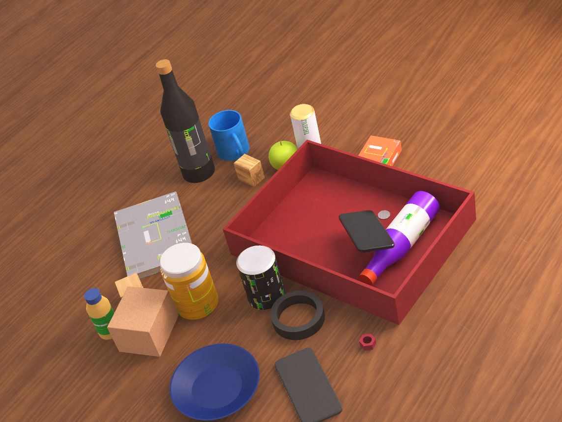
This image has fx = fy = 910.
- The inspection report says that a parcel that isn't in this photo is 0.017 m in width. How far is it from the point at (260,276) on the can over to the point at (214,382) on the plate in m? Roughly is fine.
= 0.2
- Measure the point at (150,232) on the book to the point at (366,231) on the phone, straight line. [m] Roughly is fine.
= 0.5
